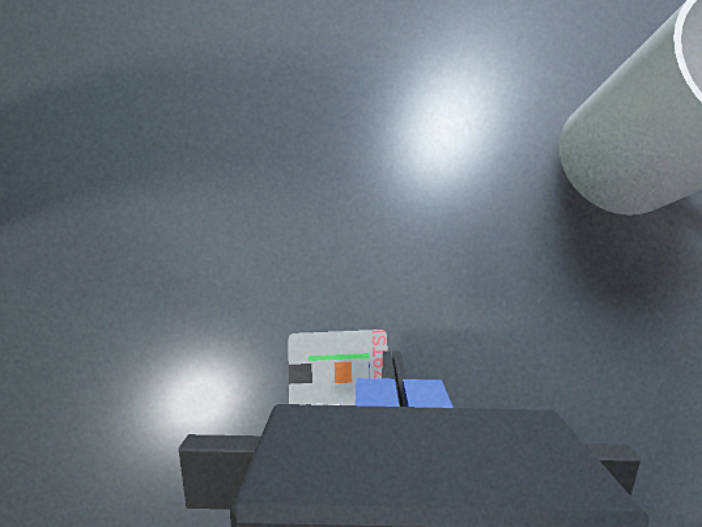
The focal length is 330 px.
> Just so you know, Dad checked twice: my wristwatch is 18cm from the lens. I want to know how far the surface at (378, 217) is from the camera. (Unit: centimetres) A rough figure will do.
~20cm
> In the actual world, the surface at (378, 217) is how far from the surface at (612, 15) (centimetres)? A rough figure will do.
~22cm
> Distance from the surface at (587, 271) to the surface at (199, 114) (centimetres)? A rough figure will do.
~25cm
